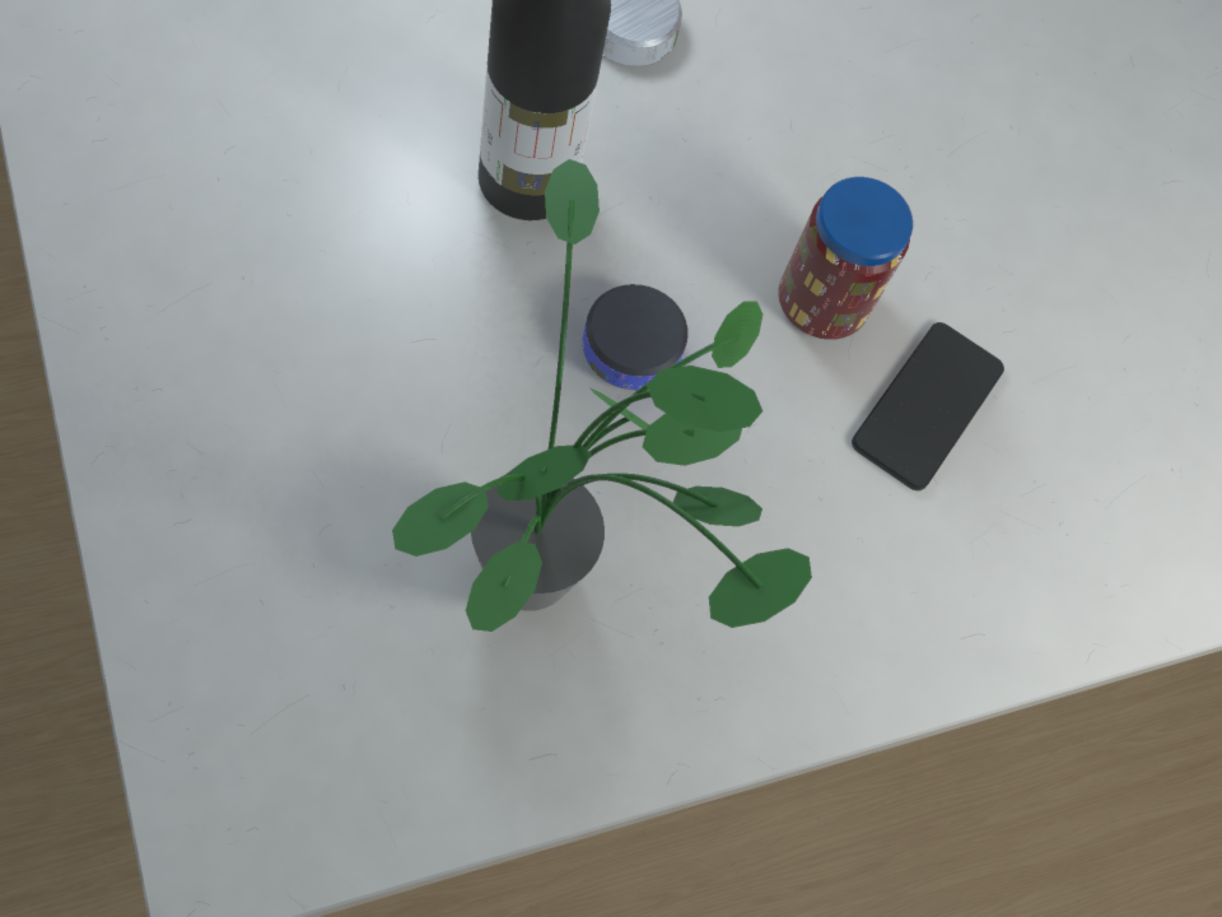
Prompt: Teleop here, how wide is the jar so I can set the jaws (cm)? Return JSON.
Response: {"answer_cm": 7.9}

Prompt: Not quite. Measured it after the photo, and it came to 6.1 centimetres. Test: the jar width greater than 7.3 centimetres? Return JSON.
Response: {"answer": false}

